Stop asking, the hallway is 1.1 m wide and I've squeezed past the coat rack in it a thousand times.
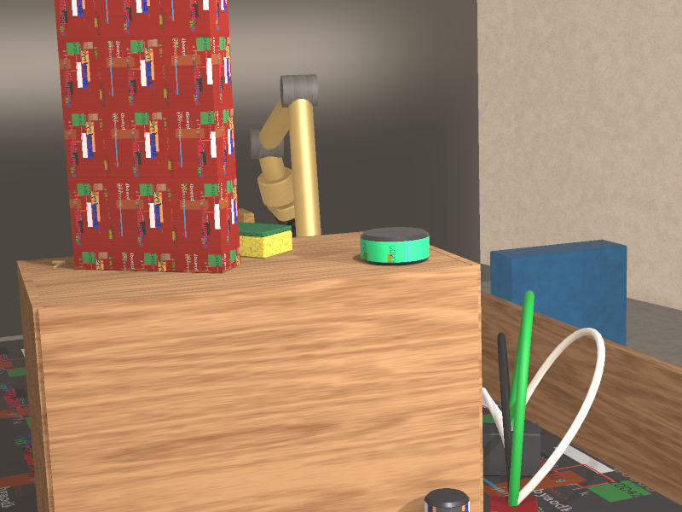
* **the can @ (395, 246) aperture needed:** 0.08 m
